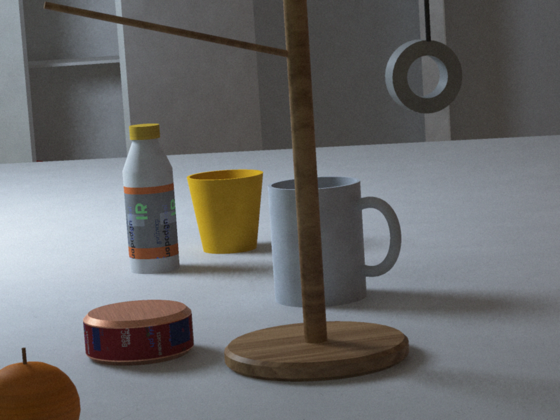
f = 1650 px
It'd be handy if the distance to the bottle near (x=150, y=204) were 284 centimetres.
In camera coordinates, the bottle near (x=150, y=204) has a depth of 163 centimetres.
